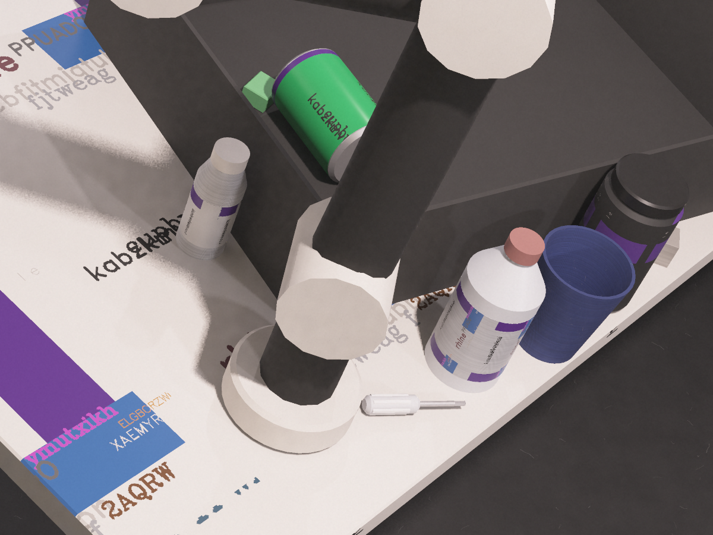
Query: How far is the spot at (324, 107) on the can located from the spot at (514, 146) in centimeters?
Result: 24
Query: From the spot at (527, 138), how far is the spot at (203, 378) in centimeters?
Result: 50
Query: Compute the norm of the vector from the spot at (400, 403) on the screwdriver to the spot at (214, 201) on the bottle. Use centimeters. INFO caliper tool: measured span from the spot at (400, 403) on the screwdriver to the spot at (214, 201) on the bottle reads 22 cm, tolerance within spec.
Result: 22
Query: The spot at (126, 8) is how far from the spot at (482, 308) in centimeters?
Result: 41
